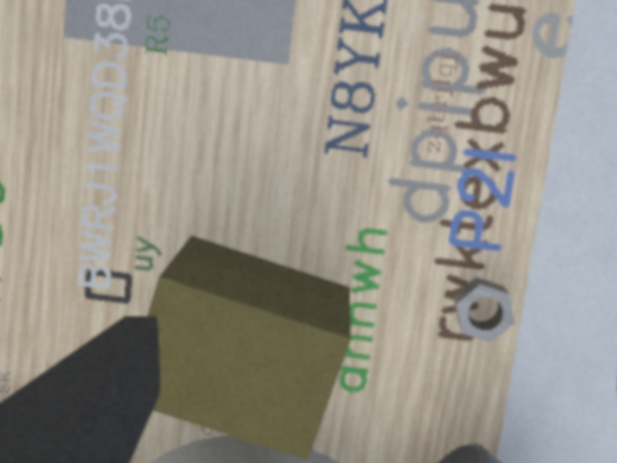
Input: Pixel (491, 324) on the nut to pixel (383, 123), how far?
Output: around 7 cm
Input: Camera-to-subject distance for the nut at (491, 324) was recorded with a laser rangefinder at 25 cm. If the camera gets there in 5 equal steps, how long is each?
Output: 5 cm
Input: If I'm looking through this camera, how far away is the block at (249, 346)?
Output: around 21.3 cm
